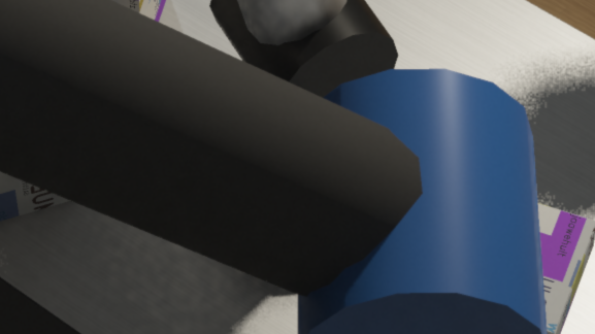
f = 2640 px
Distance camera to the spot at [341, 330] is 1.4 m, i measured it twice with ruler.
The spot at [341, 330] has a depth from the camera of 1.4 m.
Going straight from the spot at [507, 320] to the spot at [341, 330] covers 0.088 m.
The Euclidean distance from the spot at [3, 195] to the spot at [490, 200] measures 0.759 m.
